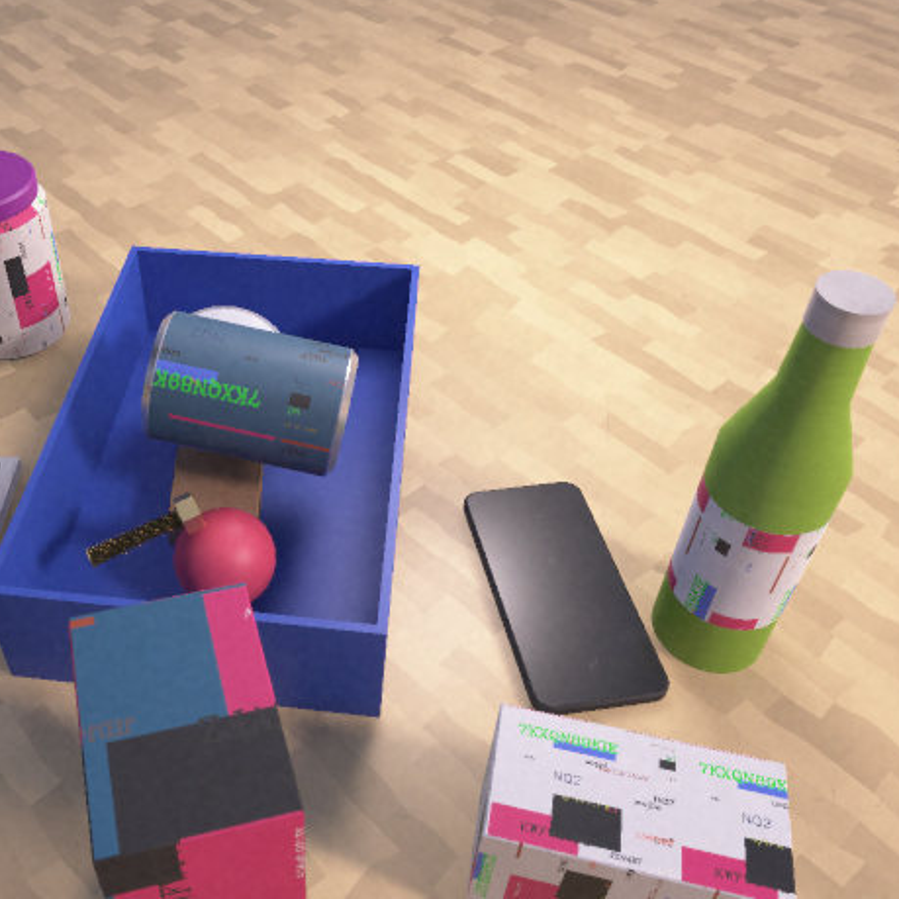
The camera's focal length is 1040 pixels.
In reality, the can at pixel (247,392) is 7.1 centimeters wide.
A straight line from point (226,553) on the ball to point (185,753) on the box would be 21.5 centimeters long.
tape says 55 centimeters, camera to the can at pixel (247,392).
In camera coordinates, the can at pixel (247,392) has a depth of 55 centimeters.
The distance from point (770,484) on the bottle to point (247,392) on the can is 25.6 centimeters.
